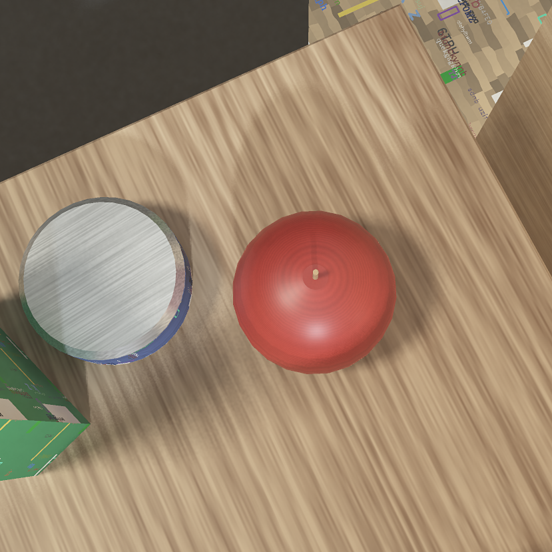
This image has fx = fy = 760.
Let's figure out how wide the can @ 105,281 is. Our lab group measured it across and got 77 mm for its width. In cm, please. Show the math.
Physical span ≈ 7.7 cm (from the question)
Answer: 7.7 cm
